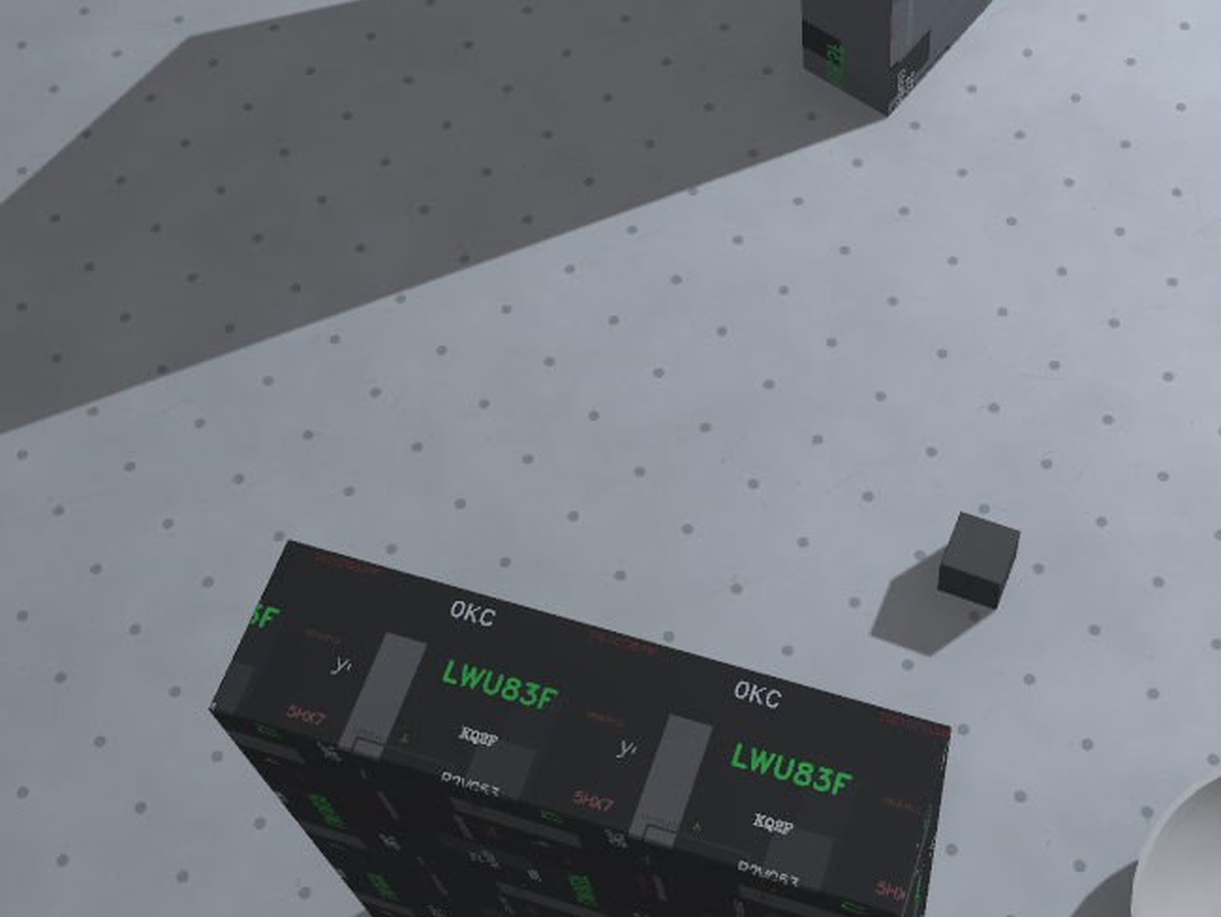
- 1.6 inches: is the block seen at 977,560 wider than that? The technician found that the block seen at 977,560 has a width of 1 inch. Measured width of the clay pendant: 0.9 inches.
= No.
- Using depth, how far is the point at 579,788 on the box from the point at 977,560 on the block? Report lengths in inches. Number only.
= 12.8
